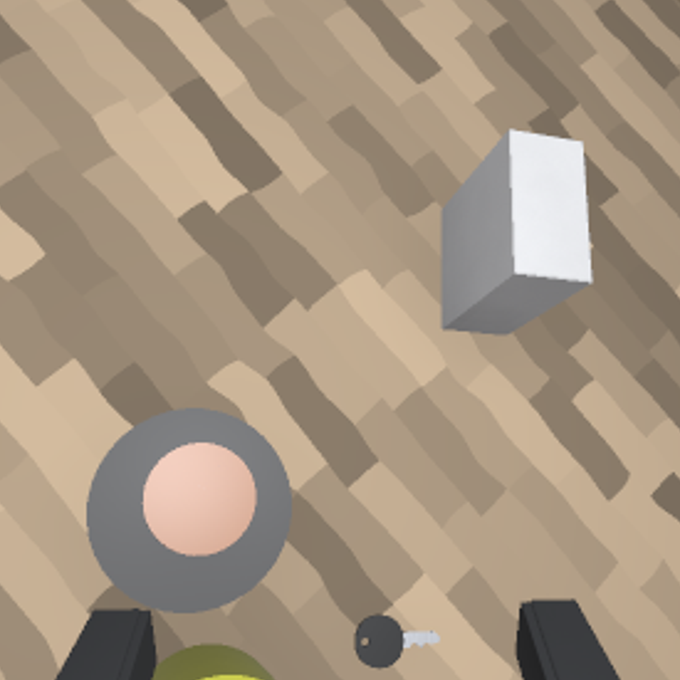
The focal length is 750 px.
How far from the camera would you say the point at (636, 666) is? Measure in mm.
around 382 mm

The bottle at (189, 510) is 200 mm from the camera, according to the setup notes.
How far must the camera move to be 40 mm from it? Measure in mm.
160 mm

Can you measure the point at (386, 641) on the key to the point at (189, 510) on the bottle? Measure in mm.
around 187 mm

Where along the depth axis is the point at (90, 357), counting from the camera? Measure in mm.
around 355 mm

